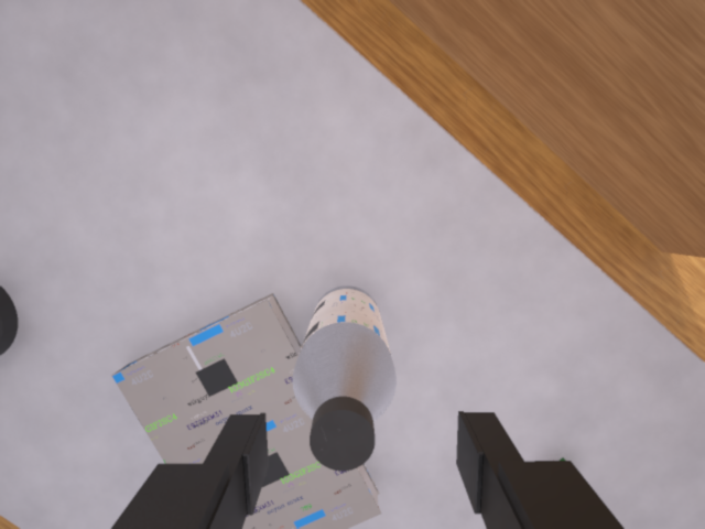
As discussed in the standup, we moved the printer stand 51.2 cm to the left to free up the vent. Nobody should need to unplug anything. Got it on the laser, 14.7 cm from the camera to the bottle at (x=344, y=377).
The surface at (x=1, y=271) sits 26.5 cm from the camera.
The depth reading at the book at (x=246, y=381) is 25.6 cm.
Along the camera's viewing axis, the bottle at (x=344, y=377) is 14.7 cm out.
